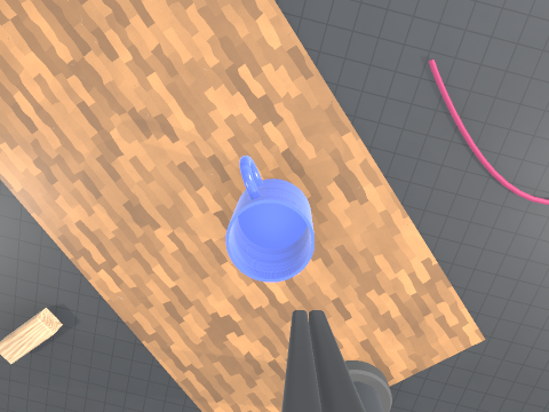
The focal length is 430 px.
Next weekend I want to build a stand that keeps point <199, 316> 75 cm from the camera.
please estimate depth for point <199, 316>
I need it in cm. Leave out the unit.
50.4
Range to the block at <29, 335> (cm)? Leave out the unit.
49.8
